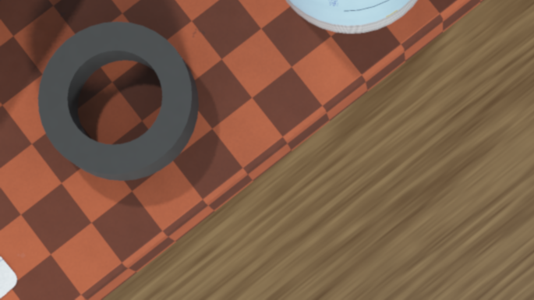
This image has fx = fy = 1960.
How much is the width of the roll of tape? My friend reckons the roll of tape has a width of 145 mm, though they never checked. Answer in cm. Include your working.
Distance ≈ 66.5 cm
Edge pixels: (61, 45), (175, 158)
Size in pixels = √((175 − 61)² + (158 − 45)²) = 161 px
Real size = distance × size in pixels / focal length = 66.5 × 161 / 1960 = 5.5 cm
